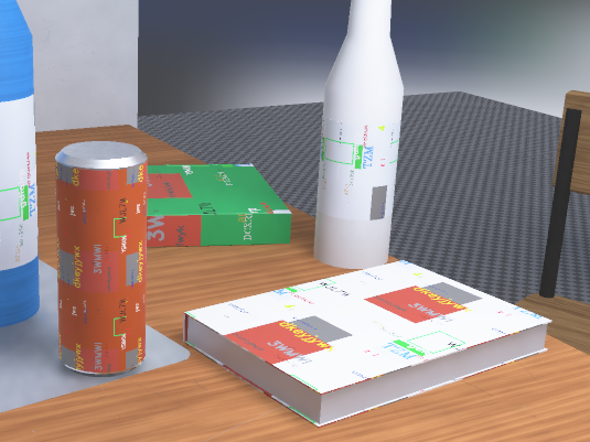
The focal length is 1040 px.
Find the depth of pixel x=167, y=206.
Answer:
85.8 cm
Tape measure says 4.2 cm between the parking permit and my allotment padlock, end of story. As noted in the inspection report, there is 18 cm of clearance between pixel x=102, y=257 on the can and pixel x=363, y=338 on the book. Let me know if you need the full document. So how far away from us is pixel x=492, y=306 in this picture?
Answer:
75.1 cm
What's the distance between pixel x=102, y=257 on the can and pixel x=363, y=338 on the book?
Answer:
18 cm
